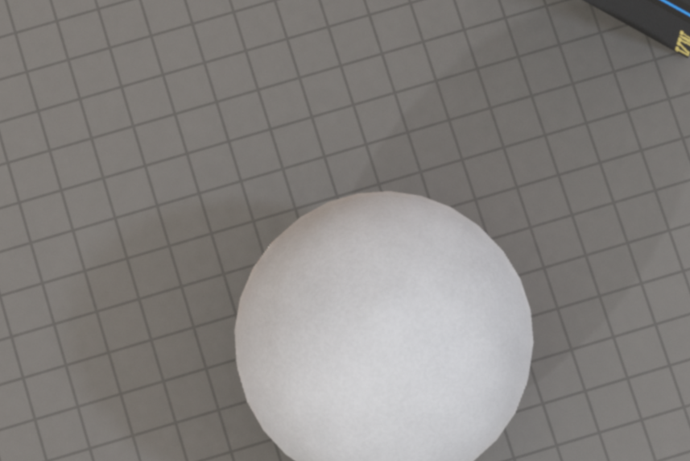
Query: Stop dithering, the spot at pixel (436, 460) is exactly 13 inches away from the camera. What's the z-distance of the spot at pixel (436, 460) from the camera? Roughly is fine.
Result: 13 inches.
